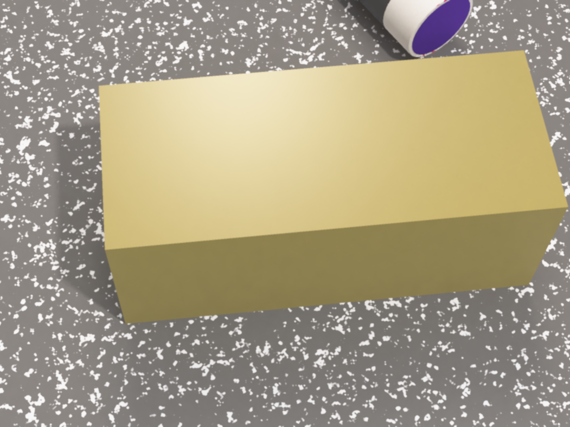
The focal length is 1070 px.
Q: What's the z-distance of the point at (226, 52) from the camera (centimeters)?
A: 34.9 cm
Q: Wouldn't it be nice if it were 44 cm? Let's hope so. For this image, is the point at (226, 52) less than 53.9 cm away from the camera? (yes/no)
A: Yes
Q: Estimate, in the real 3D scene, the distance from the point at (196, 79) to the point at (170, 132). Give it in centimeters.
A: 1.8 cm
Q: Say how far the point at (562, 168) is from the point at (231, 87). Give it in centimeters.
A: 11 cm
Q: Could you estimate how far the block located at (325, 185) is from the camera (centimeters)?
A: 27.1 cm
